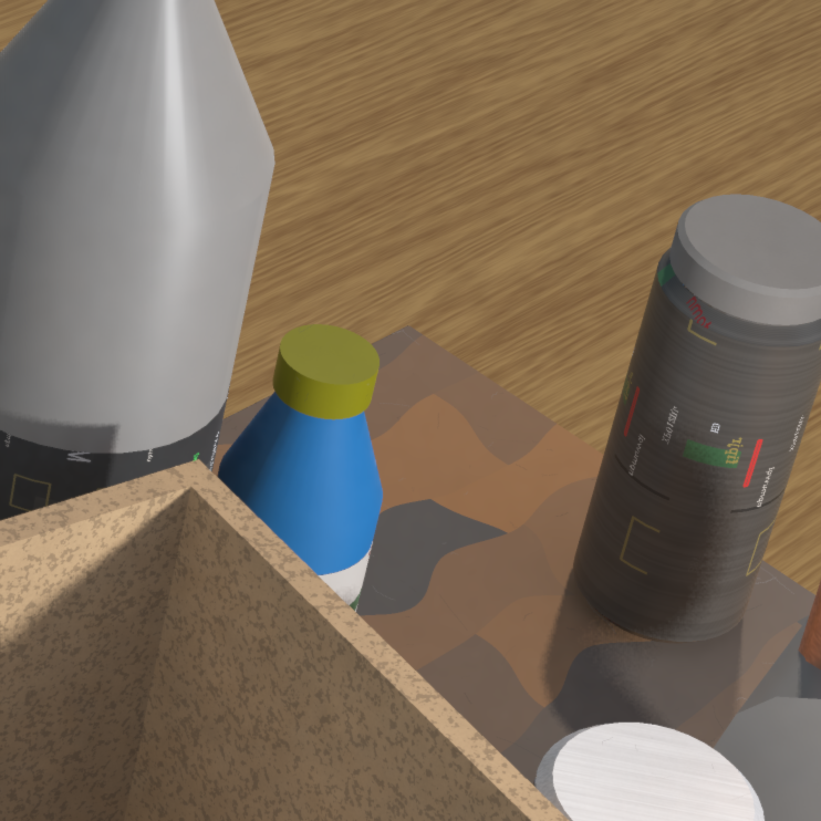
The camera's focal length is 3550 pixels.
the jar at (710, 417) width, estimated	0.063 m.
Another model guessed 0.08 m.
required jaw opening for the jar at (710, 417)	0.063 m.
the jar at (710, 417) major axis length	0.161 m.
